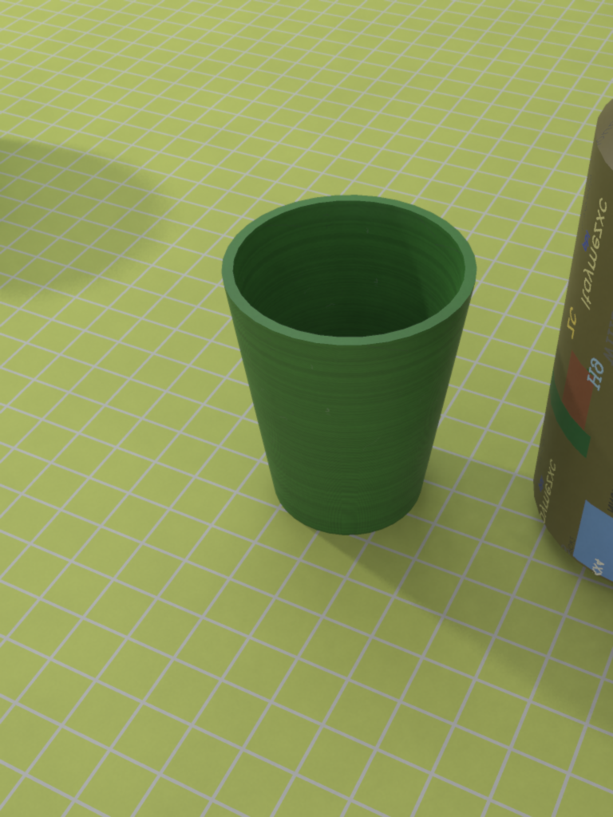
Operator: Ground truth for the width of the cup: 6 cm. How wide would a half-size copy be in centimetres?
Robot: Going by the figure you gave, it's 3 cm.
